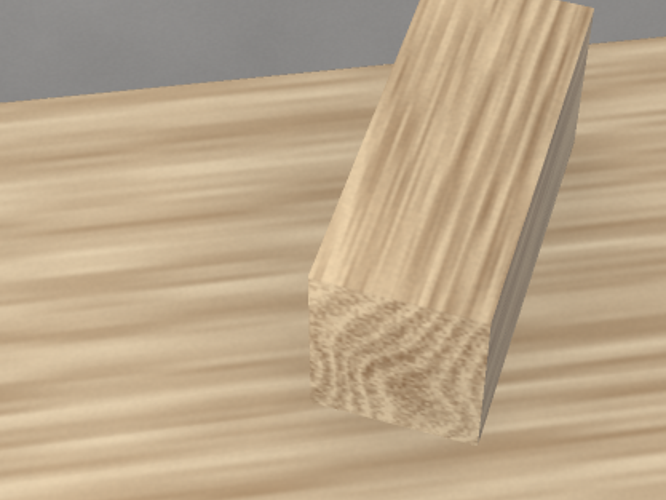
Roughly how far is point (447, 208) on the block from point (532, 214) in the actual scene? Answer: ~14 mm
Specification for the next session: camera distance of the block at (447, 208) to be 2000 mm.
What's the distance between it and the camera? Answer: ~249 mm
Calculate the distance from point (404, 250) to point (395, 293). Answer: ~7 mm
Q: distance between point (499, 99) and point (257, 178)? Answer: ~45 mm
